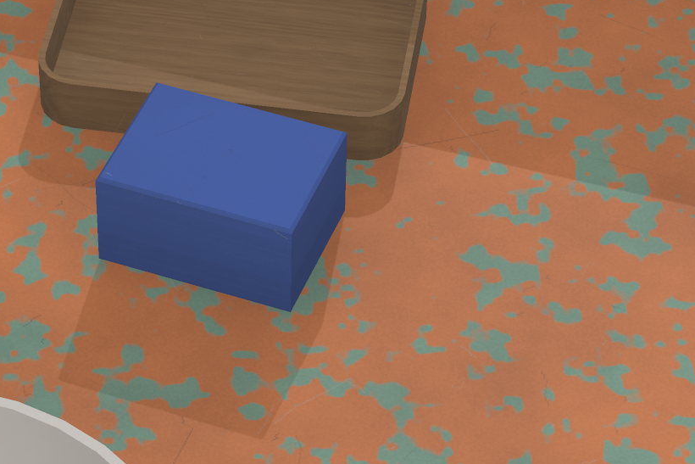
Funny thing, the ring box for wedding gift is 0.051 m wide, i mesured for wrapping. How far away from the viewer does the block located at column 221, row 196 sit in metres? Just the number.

0.894

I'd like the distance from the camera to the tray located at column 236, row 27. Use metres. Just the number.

0.991

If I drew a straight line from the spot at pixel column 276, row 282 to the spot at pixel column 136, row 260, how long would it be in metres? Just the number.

0.044

